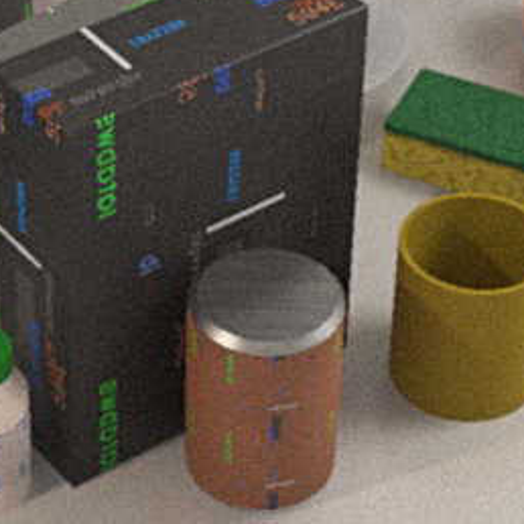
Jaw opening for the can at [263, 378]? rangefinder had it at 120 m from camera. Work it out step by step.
120 m can't be right, so I'll go by the picture.
Depth ~ 116.2 cm
Opposite edges: (188, 378), (340, 381)
Apparent span = sqrt((340 - 188)**2 + (381 - 378)**2) = 152 px
Focal length ~ 2470 px
Real span = depth * apparent span / focal length = 116.2 * 152 / 2470 = 7.2 cm
